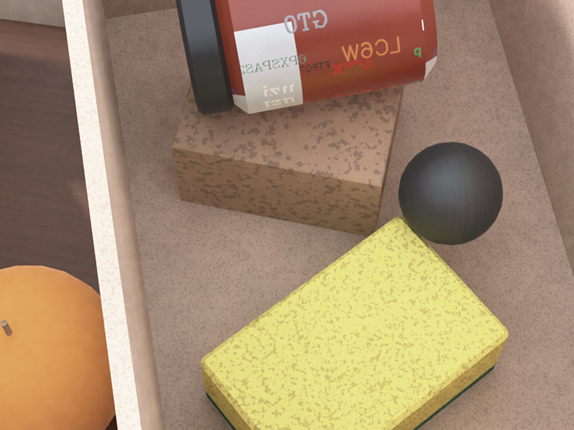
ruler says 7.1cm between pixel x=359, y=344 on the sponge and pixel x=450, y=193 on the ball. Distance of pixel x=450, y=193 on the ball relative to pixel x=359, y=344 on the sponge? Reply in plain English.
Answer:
Straight line: 7.1cm.
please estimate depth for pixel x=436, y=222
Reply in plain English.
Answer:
52cm from the camera.
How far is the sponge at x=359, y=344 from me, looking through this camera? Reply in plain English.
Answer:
51.6cm.
